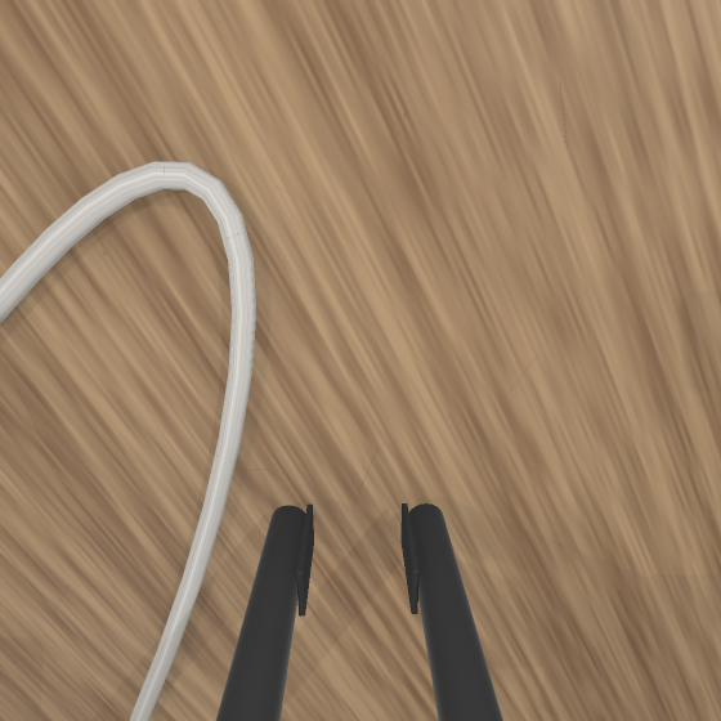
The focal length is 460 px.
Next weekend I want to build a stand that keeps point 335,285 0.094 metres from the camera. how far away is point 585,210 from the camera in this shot 0.124 metres, roughly.
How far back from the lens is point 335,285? Around 0.128 metres.
